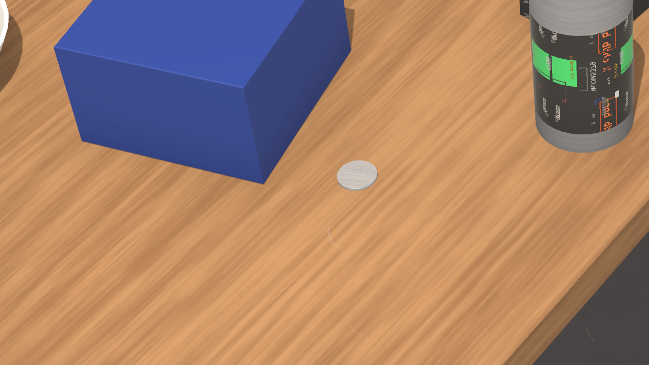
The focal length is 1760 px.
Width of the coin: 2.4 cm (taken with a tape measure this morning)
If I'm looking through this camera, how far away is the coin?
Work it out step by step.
Real span ≈ 2.4 cm, as given
Endpoints: (337, 175), (377, 175)
Apparent span = 377 − 337 = 40 px
Depth = focal length × real span ÷ apparent span = 1760 × 2.4 ÷ 40 = 105.6 cm
